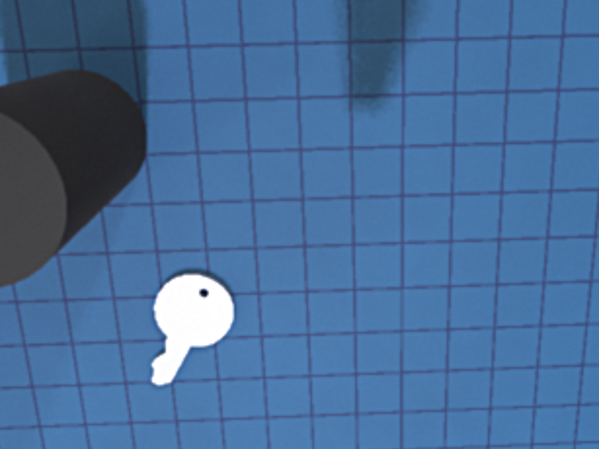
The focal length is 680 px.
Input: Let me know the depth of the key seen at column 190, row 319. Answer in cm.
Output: 23.1 centimeters
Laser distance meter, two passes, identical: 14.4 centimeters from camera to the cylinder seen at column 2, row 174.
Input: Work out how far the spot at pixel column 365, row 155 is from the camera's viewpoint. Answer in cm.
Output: 21.6 centimeters
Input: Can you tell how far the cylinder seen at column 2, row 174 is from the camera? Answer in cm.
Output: 14.4 centimeters
